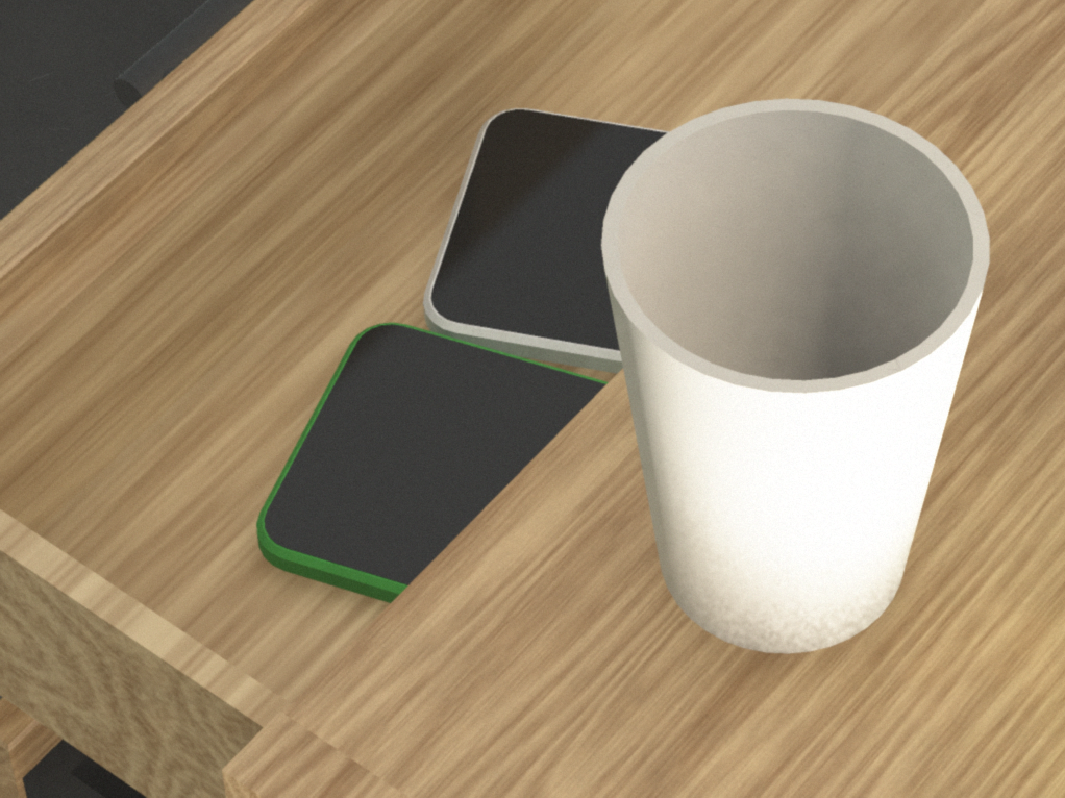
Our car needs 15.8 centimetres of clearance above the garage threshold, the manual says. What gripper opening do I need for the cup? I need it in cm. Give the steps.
Depth ≈ 72.7 cm
Edges: (615, 325), (945, 418)
Span in the image = sqrt((945 - 615)^2 + (418 - 325)^2) = 343 px
Focal length ≈ 3880 px
Physical span = depth * span in the image / focal length = 72.7 * 343 / 3880 = 6.4 cm
